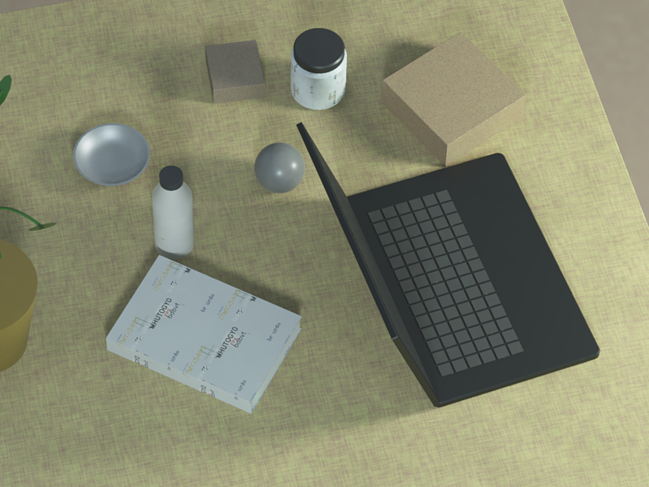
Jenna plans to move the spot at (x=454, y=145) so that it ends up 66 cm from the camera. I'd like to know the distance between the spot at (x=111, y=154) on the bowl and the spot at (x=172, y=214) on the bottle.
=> roughly 21 cm
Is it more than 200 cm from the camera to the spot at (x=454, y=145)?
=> yes
